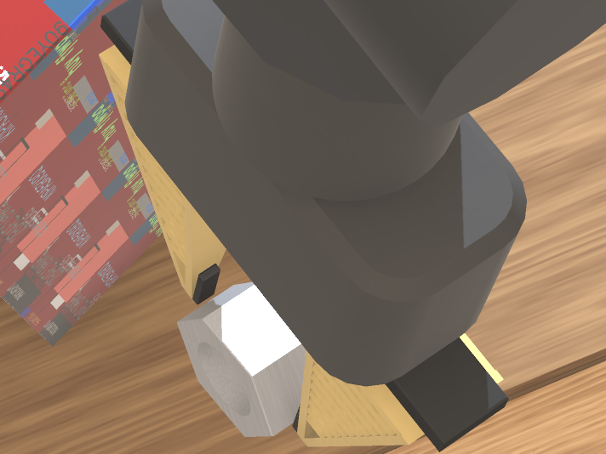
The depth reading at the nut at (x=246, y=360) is 704 mm.
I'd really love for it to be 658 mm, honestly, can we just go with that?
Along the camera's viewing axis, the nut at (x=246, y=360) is 704 mm out.
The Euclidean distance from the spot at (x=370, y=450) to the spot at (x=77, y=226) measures 167 mm.
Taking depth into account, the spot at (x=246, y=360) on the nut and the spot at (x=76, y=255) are 276 mm apart.
